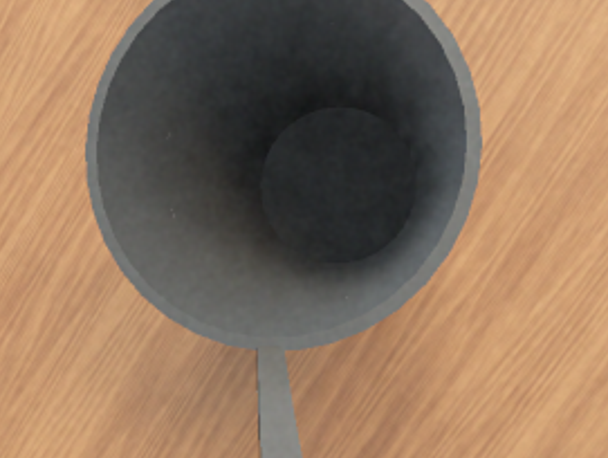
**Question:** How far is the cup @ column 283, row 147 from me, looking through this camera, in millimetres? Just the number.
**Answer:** 251

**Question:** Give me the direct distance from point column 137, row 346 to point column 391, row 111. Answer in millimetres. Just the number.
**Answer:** 136

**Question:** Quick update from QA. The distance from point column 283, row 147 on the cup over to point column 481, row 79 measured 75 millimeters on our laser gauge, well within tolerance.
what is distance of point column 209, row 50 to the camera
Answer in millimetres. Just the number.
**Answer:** 180

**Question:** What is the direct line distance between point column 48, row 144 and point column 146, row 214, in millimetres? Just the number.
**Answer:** 128

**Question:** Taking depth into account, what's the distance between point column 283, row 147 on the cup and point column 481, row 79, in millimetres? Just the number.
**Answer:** 75

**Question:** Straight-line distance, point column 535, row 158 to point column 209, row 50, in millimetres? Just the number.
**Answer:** 123

